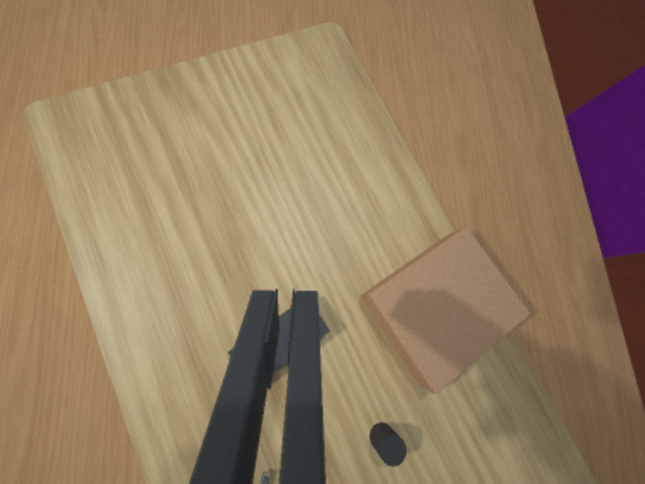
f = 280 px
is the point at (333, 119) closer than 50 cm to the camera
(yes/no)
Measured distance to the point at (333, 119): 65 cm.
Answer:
No
